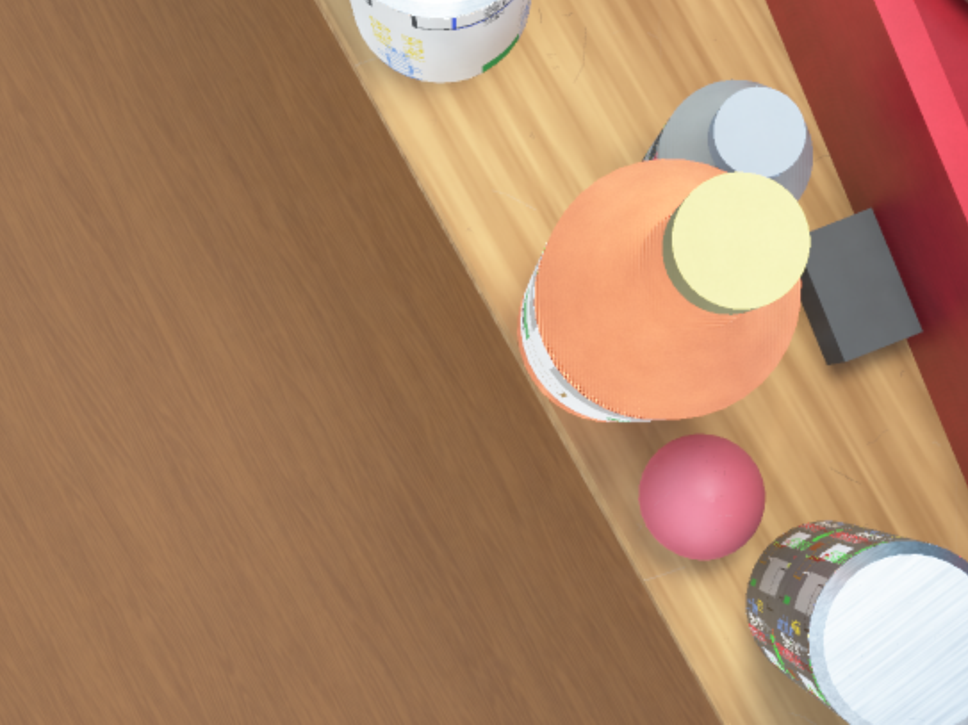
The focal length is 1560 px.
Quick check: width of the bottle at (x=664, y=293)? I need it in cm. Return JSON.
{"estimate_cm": 7.6}
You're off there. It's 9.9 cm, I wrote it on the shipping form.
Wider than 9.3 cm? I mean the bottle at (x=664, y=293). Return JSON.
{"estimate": true}
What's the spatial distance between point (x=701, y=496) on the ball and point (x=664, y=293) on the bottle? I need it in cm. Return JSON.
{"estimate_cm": 29.8}
